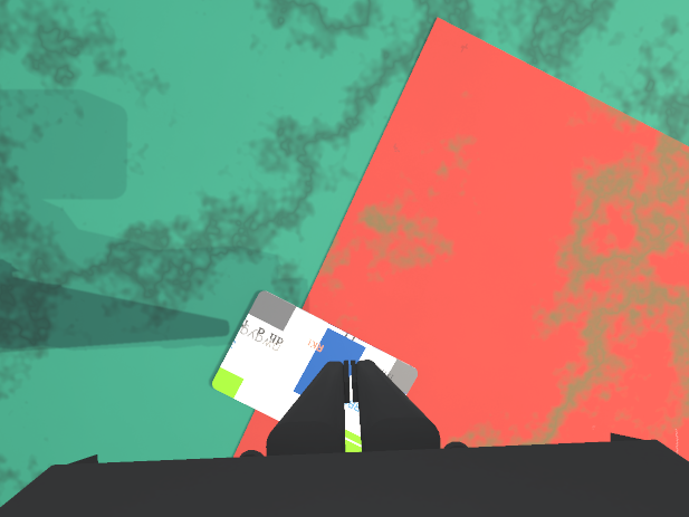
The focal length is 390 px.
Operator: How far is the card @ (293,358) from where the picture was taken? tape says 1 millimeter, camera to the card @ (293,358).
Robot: That 1 millimeter doesn't fit this picture. I'd estimate 189 millimeters.
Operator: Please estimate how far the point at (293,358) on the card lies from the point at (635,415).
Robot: about 173 millimeters
